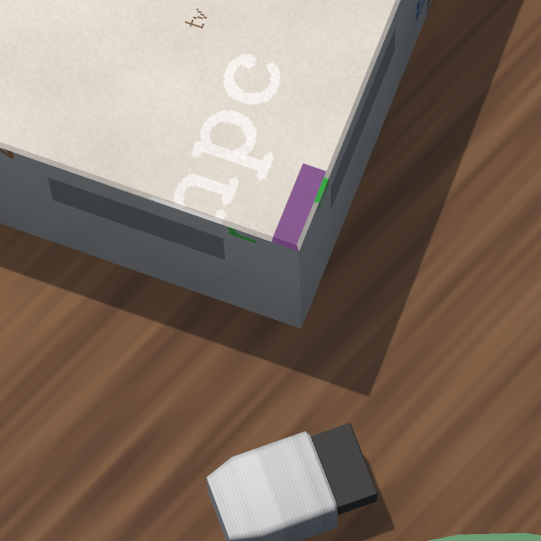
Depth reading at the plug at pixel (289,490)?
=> 0.64 m
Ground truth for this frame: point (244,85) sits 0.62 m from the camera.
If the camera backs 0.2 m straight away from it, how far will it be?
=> 0.82 m
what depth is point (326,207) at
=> 0.624 m
